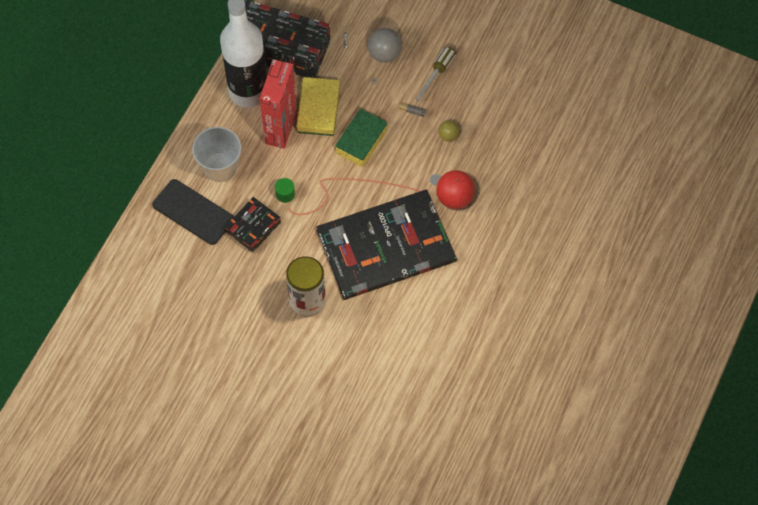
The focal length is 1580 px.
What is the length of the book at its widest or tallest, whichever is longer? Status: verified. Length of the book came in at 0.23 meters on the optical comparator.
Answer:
Based on your figure, 0.23 meters.
